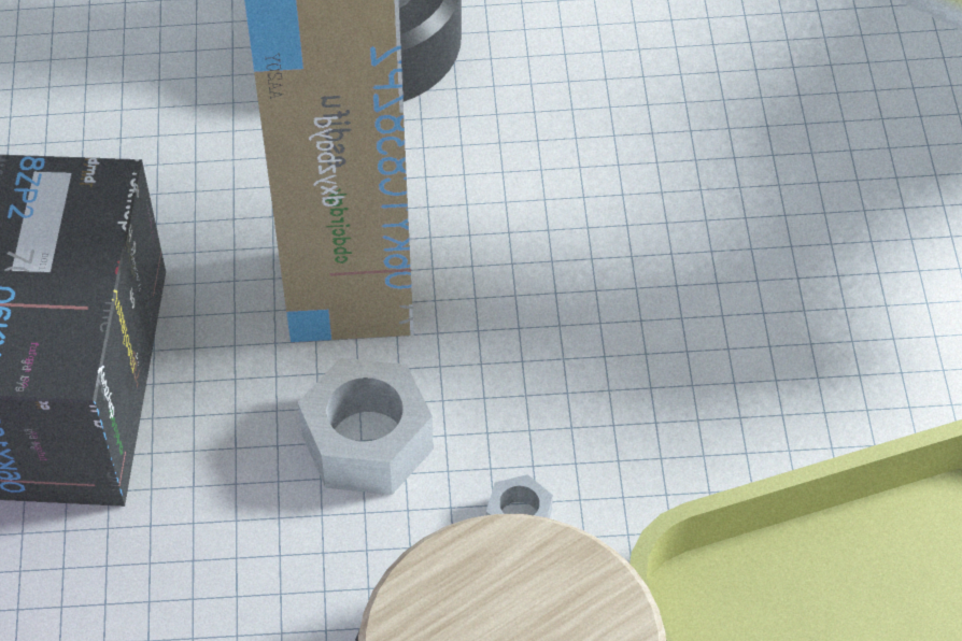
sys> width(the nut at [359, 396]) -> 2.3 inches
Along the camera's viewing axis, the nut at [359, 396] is 36 inches out.
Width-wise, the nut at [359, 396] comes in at 2.3 inches.
